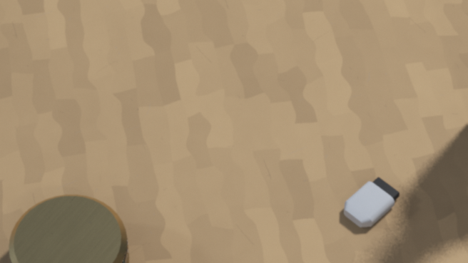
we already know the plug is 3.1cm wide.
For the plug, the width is 3.1cm.
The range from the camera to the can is 110cm.
